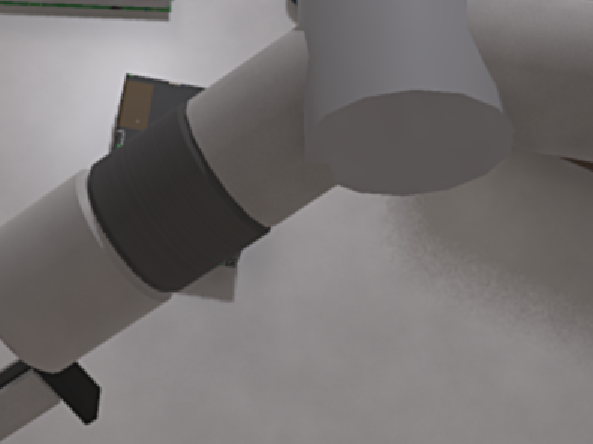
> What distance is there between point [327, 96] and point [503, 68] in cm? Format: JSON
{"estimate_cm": 5.6}
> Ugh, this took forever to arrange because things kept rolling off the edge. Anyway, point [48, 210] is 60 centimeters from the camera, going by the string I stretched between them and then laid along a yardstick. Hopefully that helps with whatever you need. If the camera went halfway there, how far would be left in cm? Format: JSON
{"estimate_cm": 30}
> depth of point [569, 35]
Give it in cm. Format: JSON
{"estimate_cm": 55.2}
